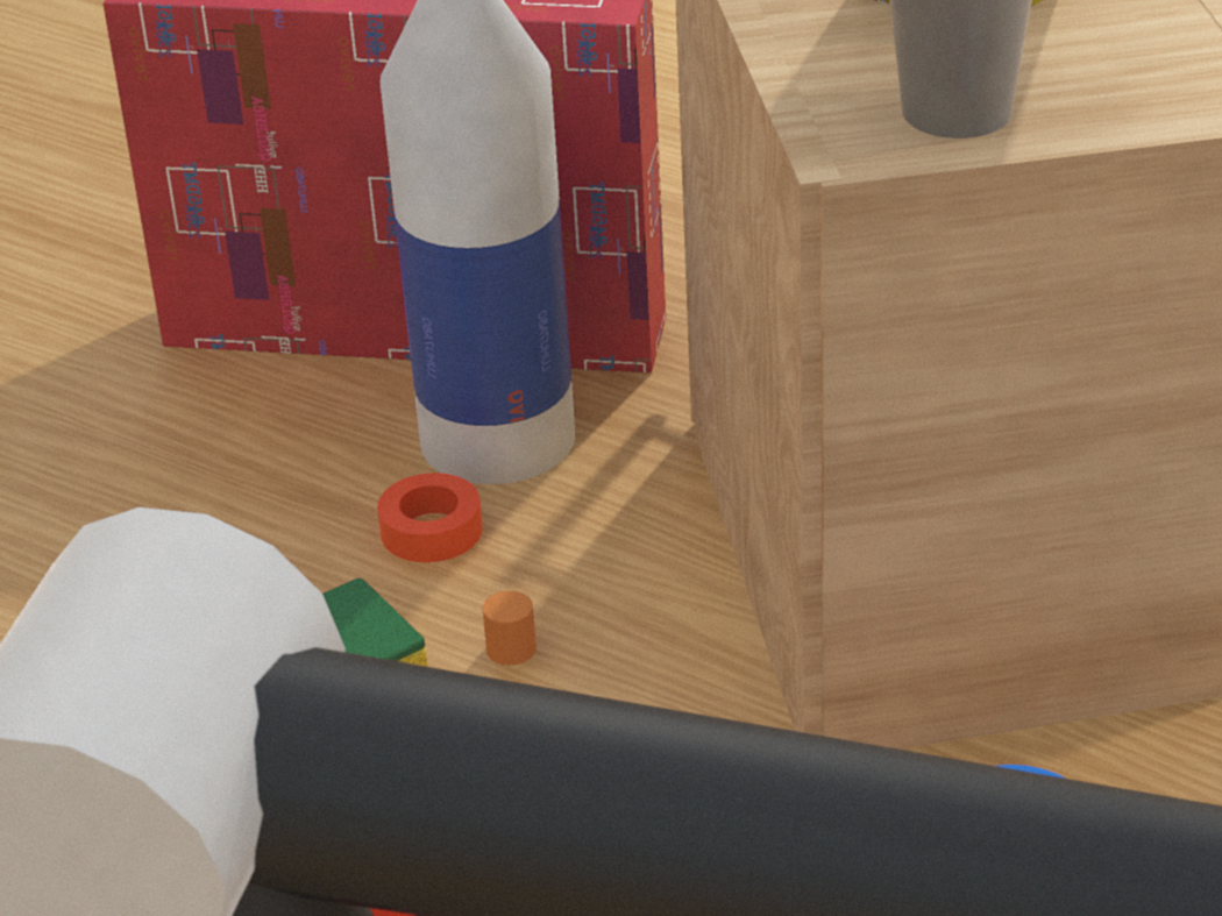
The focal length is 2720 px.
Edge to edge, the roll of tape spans 0.2 feet.
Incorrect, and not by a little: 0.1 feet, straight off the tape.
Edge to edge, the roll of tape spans 0.1 feet.
